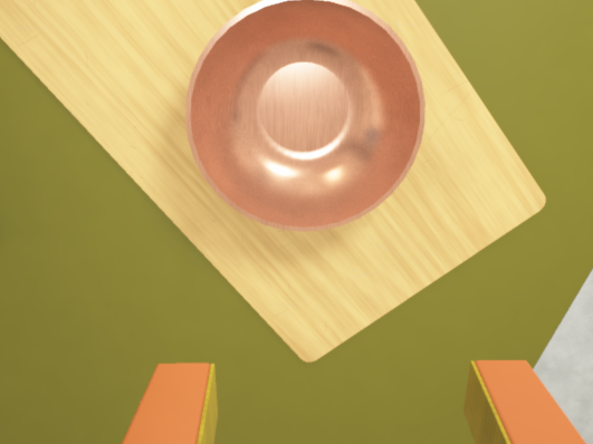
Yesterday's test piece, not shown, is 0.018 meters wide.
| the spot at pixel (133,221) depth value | 0.419 meters. |
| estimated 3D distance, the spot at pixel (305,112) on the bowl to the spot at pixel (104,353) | 0.232 meters. |
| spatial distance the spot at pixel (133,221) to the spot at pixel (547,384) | 1.173 meters. |
